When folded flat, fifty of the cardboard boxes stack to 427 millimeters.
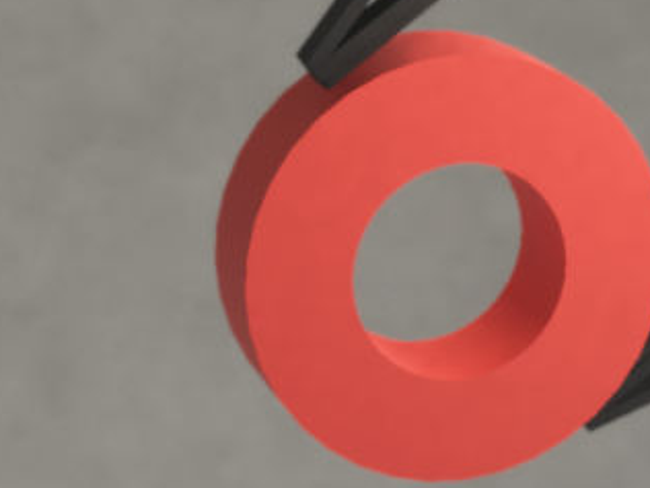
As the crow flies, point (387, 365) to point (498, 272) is 1357 millimeters.
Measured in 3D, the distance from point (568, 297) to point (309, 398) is 41 millimeters.
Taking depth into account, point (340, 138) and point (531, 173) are 29 millimeters apart.
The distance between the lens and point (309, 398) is 342 millimeters.
